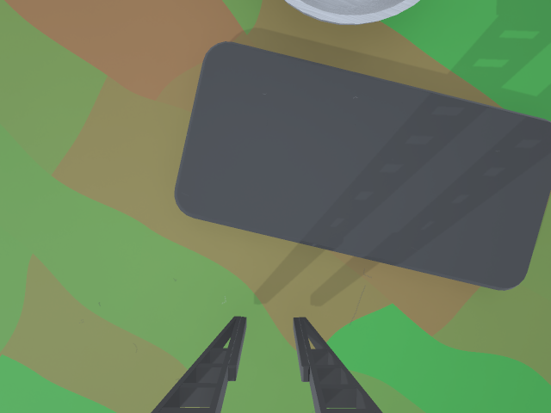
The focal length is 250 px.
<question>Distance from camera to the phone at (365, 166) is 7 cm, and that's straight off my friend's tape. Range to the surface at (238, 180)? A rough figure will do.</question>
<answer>Approx. 7 cm.</answer>
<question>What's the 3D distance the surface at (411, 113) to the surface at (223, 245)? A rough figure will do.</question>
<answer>Approx. 7 cm.</answer>
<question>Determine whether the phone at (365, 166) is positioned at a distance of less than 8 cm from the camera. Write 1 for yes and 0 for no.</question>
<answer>1</answer>
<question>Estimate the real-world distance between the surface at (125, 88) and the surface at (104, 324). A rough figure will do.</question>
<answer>Approx. 7 cm.</answer>
